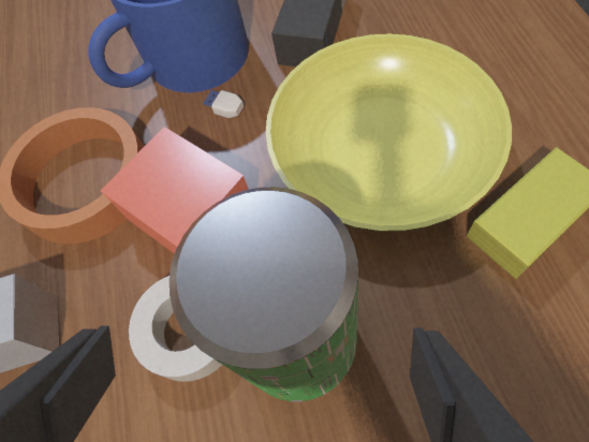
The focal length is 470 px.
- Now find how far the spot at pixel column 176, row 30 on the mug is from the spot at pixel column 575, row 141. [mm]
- 274 mm.
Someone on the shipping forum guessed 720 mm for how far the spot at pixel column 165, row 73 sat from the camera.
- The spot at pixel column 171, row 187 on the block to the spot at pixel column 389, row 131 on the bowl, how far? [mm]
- 151 mm.
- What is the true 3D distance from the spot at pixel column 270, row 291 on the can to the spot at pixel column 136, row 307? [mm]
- 142 mm.
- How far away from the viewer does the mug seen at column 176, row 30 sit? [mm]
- 306 mm.
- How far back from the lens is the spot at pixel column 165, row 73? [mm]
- 345 mm.
